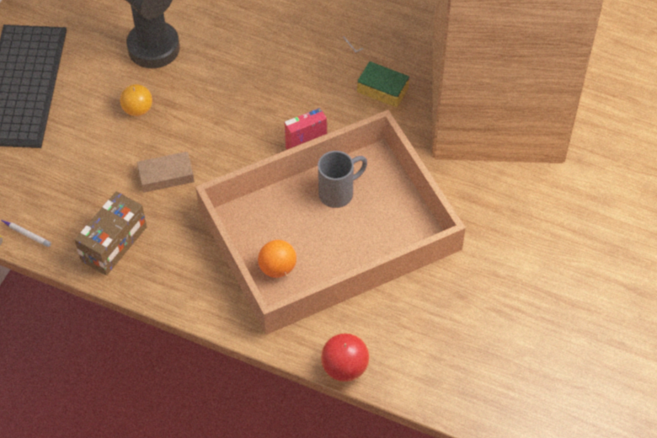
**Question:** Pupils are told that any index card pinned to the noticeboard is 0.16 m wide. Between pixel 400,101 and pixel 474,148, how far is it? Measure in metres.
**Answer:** The segment joining pixel 474,148 and pixel 400,101 has a length of 0.2 m.

